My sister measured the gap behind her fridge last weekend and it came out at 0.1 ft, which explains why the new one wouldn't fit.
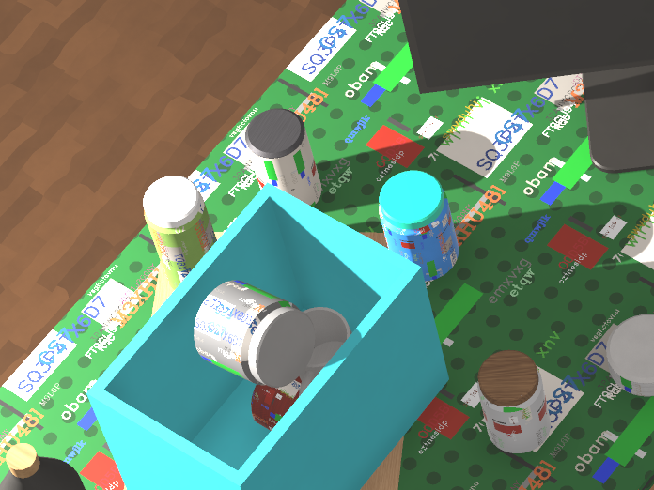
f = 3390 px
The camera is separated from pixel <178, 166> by 16.4 ft.
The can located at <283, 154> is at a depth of 12 ft.
